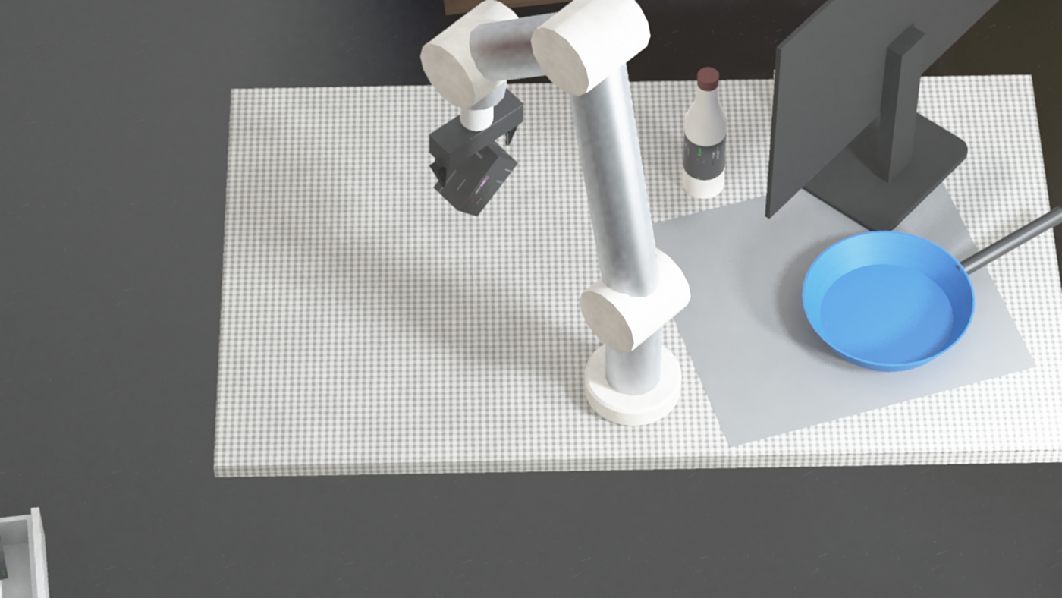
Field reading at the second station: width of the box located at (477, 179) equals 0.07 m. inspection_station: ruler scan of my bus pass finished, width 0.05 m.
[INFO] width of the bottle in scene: 0.06 m
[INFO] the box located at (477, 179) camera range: 5.39 m
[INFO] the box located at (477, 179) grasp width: 0.07 m
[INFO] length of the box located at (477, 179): 0.12 m
